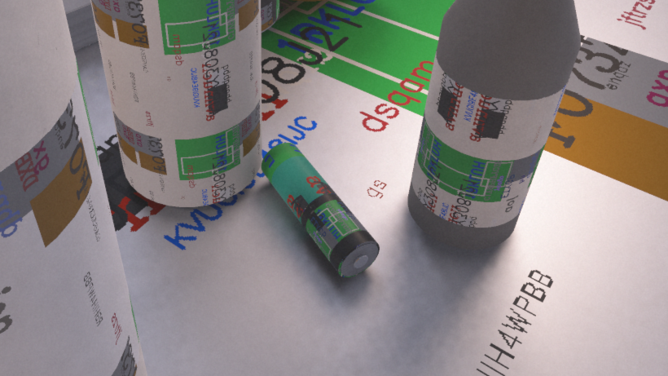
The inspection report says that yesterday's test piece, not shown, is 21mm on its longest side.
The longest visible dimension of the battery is 72mm.
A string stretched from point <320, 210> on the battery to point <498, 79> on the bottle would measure 95mm.
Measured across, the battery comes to 20mm.
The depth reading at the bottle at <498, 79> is 237mm.
